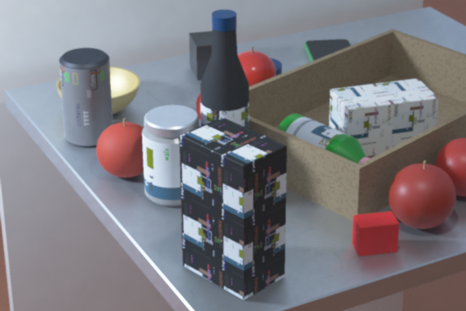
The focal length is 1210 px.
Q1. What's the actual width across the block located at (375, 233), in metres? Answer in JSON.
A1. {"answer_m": 0.05}

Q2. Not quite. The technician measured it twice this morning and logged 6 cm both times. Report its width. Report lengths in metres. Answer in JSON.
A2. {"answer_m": 0.06}

